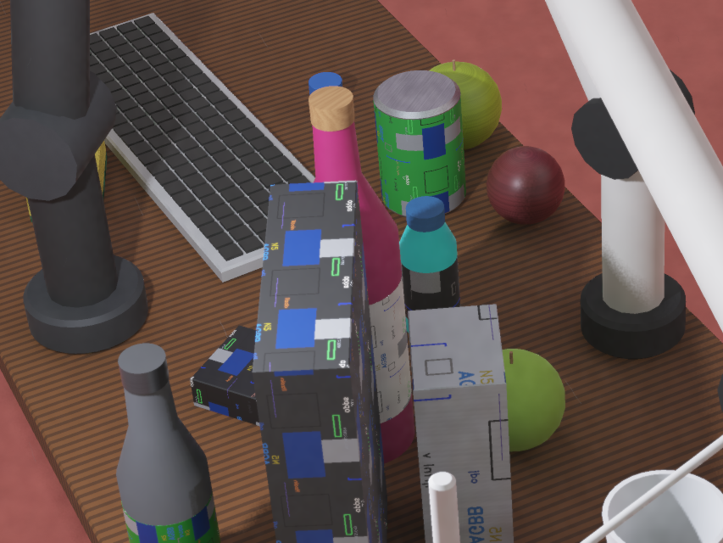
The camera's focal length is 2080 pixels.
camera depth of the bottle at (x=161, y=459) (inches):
52
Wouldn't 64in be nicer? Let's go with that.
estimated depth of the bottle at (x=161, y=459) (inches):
52
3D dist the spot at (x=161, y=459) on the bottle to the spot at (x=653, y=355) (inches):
18
